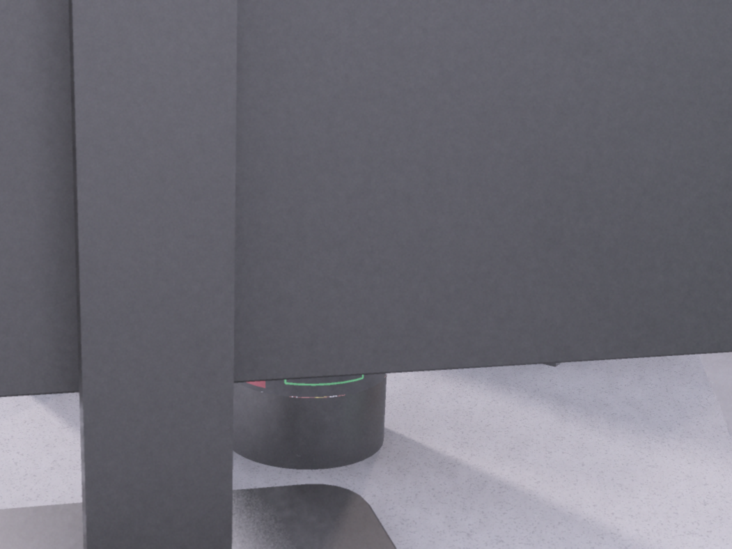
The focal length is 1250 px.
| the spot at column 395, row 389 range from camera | 0.762 meters |
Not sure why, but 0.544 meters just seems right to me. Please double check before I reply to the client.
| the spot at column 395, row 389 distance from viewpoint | 0.762 meters |
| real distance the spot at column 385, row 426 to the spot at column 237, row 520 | 0.157 meters |
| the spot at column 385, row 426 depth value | 0.706 meters |
